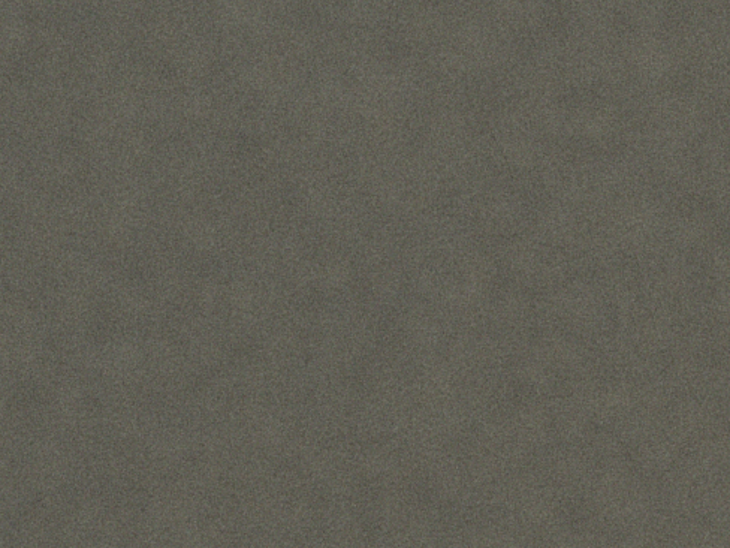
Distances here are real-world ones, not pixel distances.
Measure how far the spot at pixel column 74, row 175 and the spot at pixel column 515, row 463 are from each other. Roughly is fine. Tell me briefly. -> roughly 8 cm
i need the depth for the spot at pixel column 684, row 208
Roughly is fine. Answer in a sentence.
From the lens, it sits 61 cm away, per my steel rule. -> It's 61 cm, as stated.
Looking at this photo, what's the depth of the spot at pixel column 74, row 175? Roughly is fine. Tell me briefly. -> 61 cm from the camera.
